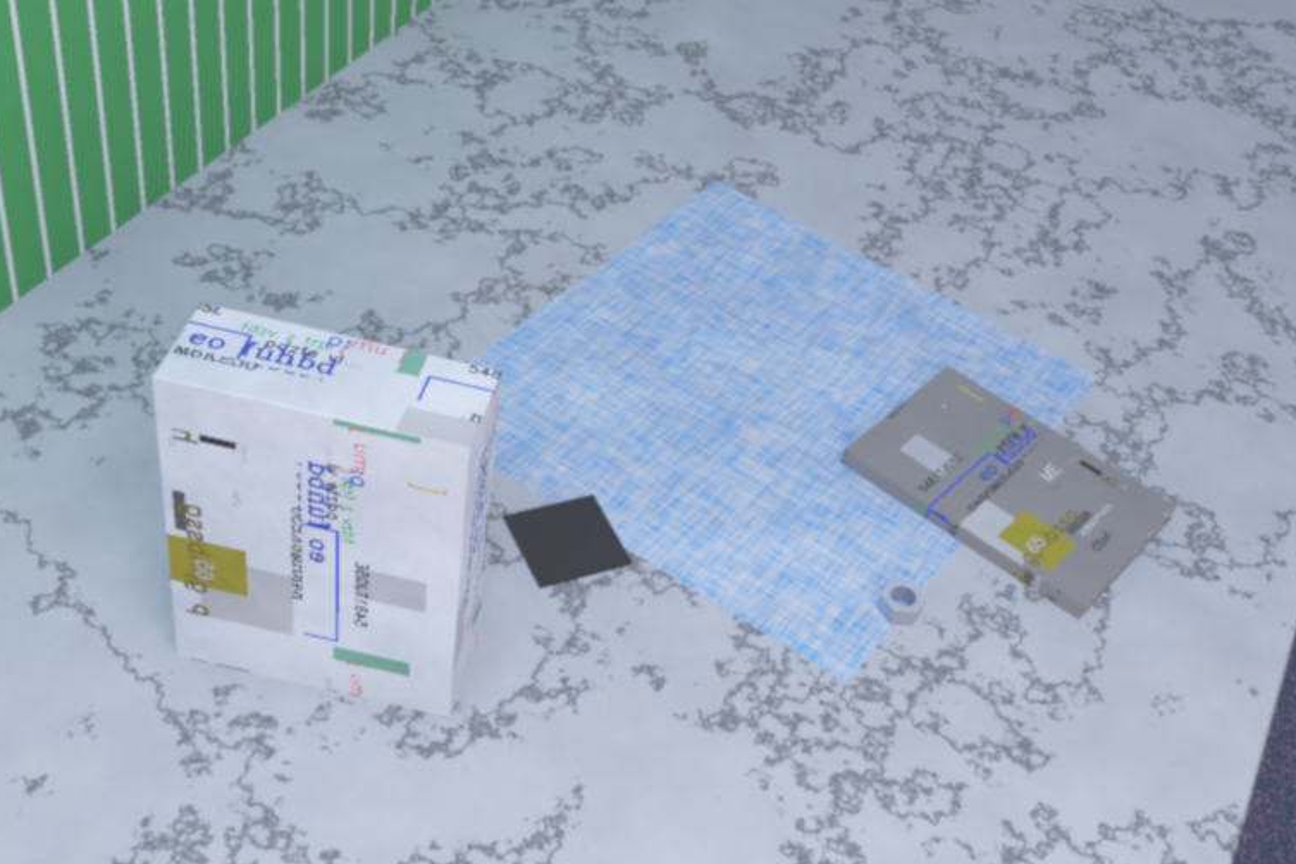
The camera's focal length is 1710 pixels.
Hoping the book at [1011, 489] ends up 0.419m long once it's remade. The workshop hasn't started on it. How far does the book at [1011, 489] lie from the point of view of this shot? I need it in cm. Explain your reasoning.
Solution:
Physical span ≈ 19.5 cm
Edges: (895, 410), (1128, 563)
Span in the image = √((1128 − 895)² + (563 − 410)²) = 279 px
Depth = focal length × physical span / span in the image = 1710 × 19.5 / 279 = 119.5 cm
